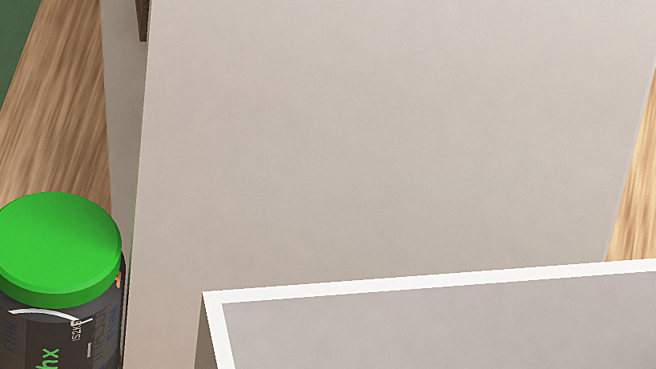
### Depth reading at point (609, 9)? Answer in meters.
About 1.31 m.

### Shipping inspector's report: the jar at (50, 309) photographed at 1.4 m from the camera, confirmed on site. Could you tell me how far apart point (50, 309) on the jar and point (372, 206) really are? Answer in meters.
About 0.16 m.

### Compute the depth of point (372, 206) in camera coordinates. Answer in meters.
About 1.39 m.

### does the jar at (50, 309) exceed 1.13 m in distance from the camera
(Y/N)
Y.

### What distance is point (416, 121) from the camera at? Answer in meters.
About 1.35 m.

